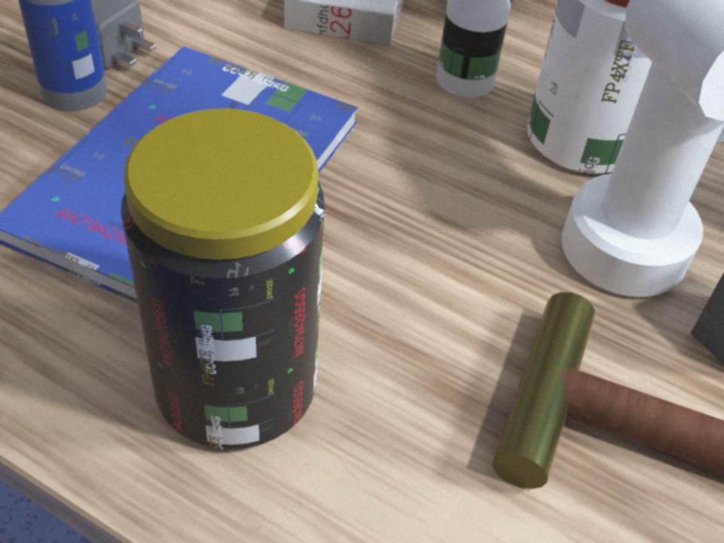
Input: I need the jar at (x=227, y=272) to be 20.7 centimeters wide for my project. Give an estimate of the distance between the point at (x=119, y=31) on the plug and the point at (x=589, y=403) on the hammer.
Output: 40.7 centimeters
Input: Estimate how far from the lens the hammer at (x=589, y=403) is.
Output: 45 centimeters
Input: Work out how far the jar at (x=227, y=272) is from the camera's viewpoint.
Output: 34.4 centimeters
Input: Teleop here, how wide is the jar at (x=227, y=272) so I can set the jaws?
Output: 7.9 centimeters
